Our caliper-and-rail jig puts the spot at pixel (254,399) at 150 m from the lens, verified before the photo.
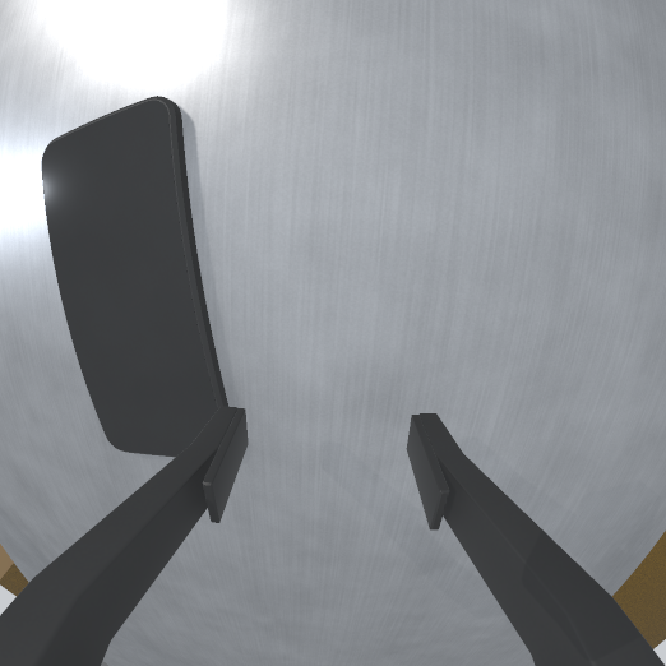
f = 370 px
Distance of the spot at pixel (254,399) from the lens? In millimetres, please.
That 150 m doesn't fit this picture. I'd estimate 146 mm.

